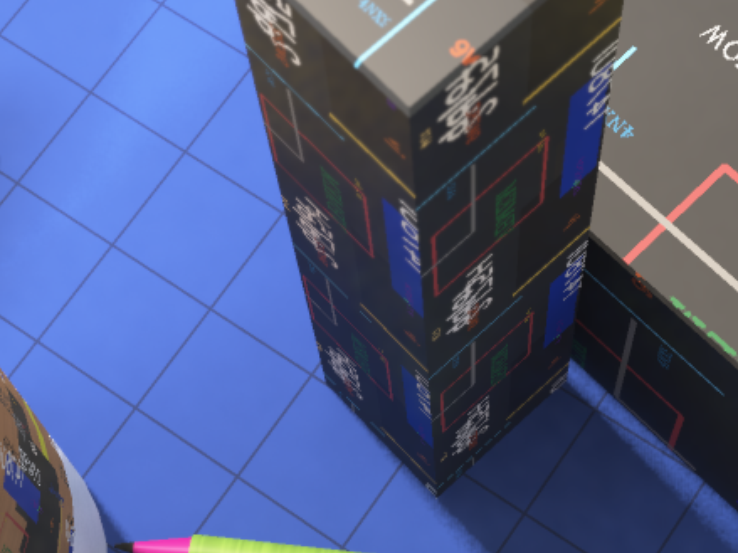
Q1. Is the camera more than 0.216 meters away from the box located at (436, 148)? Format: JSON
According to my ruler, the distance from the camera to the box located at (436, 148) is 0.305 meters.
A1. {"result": true}

